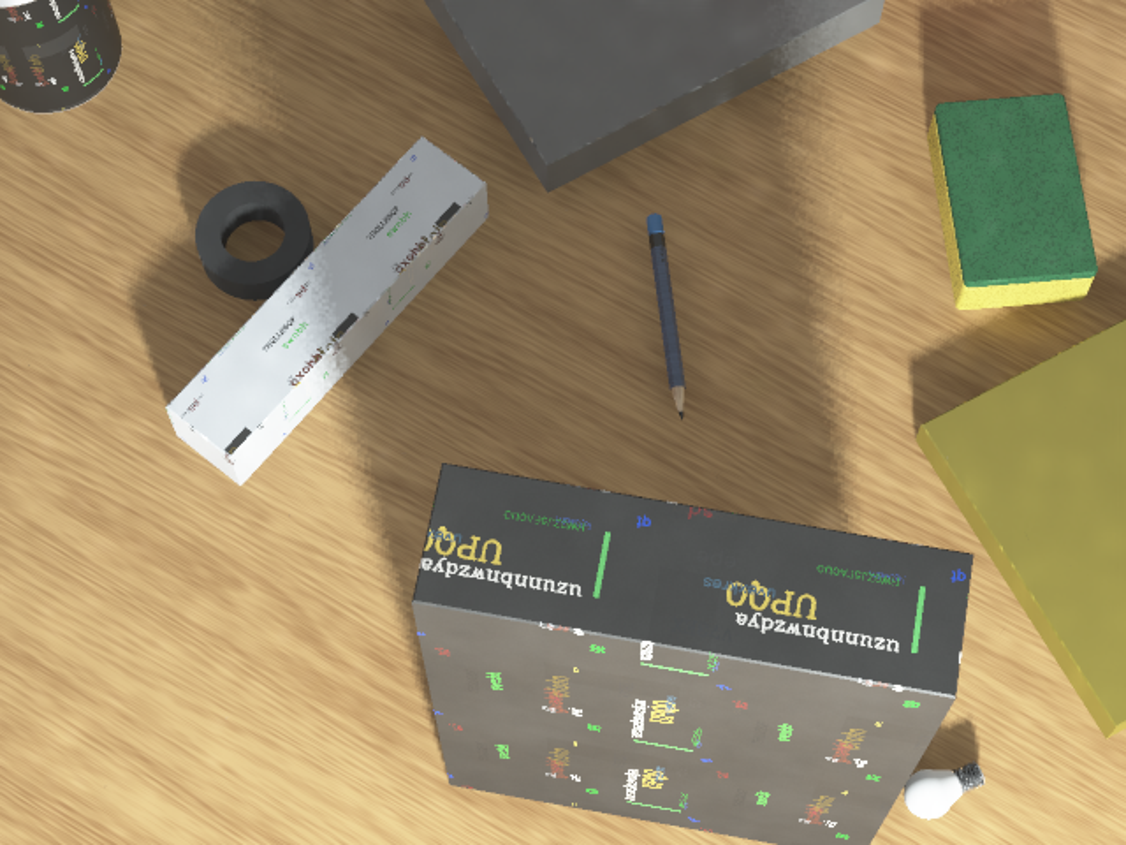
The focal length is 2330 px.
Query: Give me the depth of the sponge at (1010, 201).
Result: 1142 mm.
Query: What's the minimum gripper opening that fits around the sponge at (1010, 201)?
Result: 69 mm.
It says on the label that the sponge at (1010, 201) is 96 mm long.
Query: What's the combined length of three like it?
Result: 288 mm.
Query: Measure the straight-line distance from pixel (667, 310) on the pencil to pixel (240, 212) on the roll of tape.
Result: 200 mm.
